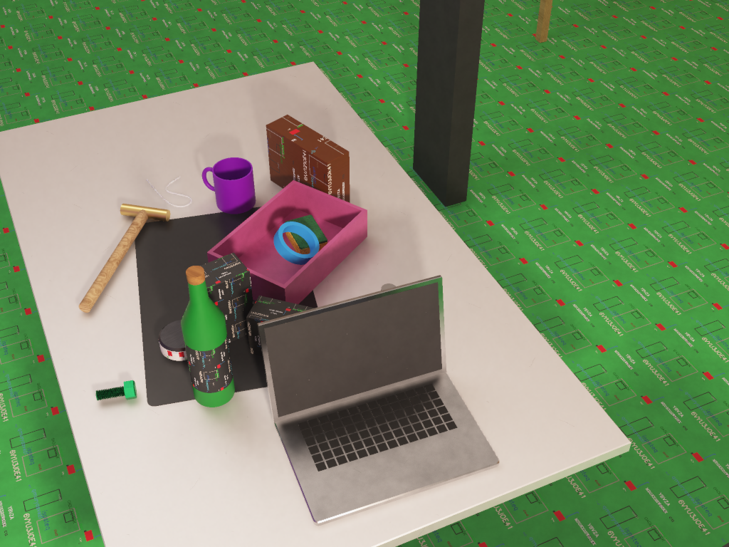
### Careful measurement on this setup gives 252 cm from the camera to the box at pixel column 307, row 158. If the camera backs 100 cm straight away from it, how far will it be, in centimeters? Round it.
352 cm

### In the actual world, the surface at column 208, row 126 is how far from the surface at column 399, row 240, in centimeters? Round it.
80 cm

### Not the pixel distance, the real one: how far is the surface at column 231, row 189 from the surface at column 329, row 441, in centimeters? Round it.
85 cm

